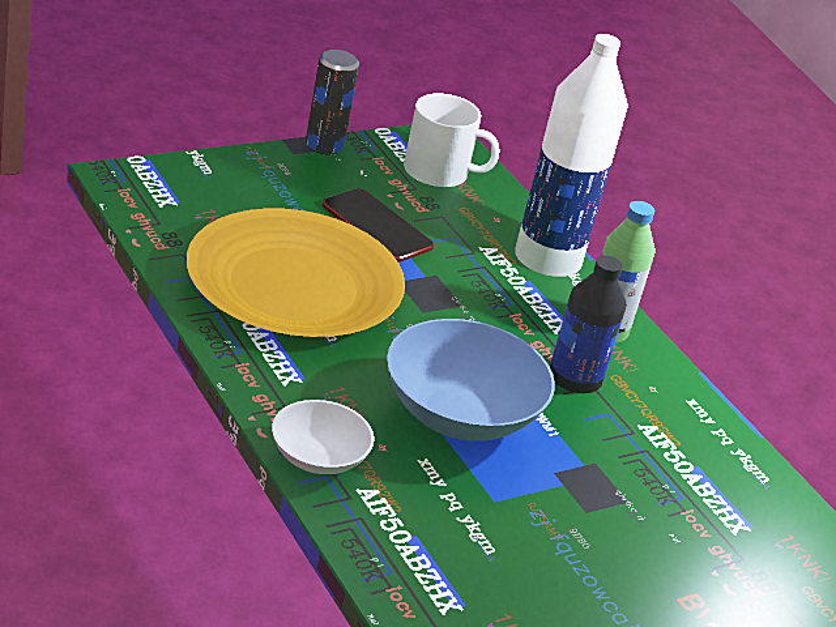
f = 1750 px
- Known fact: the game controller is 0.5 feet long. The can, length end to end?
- Roughly 0.5 feet.
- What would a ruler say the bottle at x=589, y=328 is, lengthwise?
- I'd put the bottle at x=589, y=328 at 0.6 feet.
